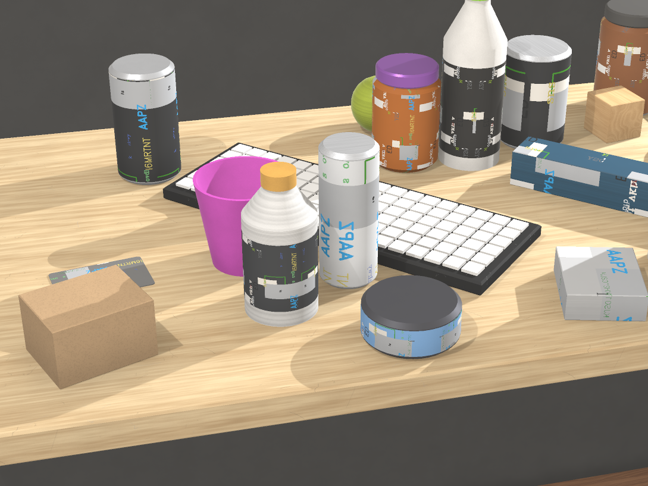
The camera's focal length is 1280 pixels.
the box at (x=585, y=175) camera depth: 128.8 centimetres
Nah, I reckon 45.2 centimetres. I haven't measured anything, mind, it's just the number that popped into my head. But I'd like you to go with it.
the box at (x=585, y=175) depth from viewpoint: 128.8 centimetres
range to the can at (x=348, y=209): 110.7 centimetres
